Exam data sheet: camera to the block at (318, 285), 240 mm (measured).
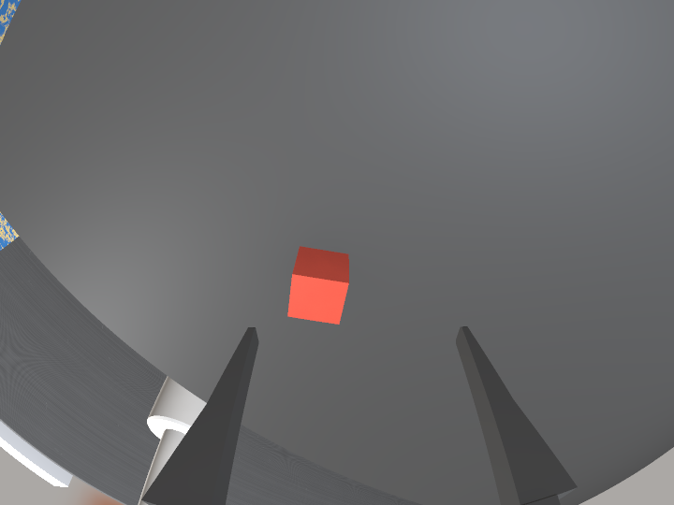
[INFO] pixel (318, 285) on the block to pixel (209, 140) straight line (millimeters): 139
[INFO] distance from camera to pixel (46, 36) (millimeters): 167
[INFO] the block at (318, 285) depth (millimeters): 240
